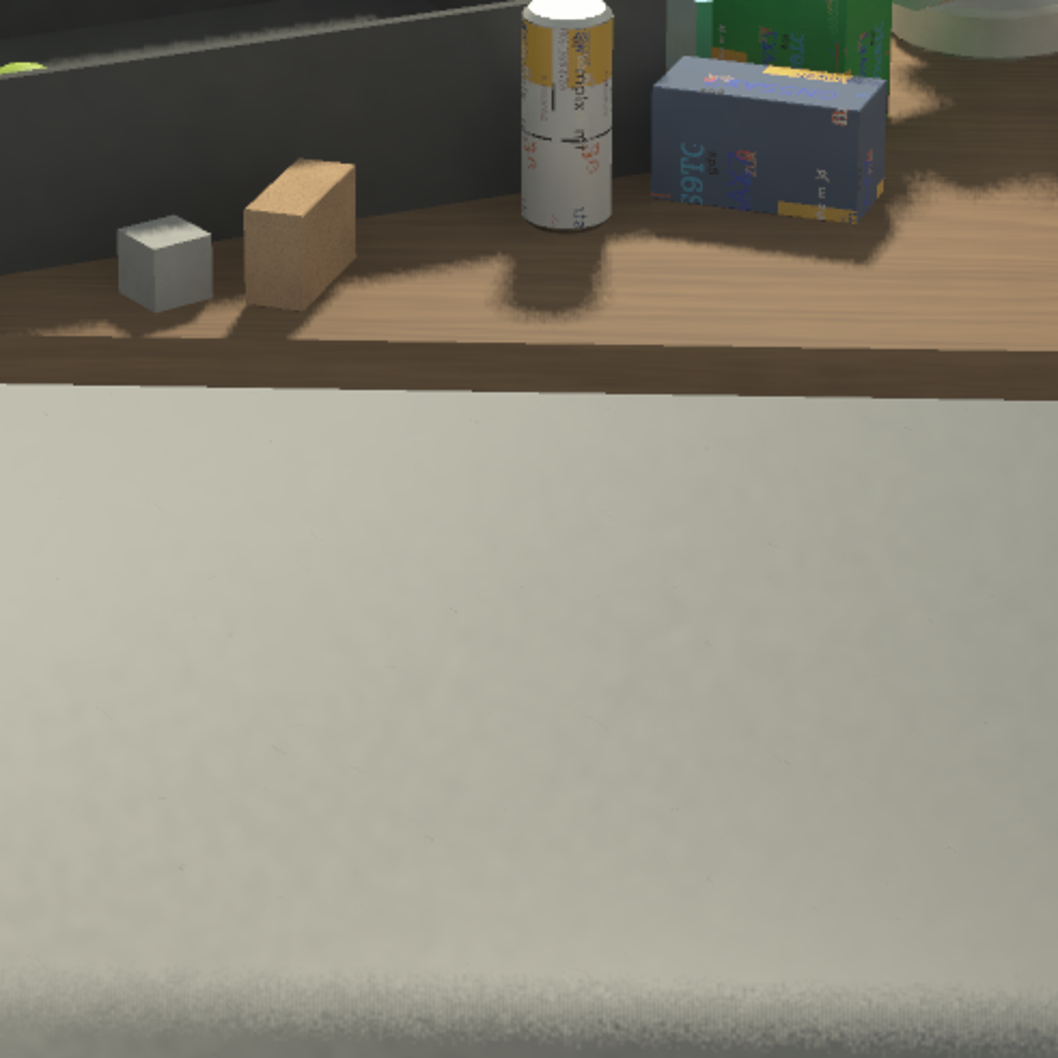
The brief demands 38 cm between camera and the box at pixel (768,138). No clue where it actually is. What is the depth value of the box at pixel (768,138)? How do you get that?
Actual size ≈ 8.8 cm
Edges: (759, 213), (776, 67)
Size in the image = √((776 - 759)² + (213 - 67)²) = 147 px
Focal length ≈ 4730 px
Distance from the camera = focal length × actual size / size in the image = 4730 × 8.8 / 147 = 283.2 cm
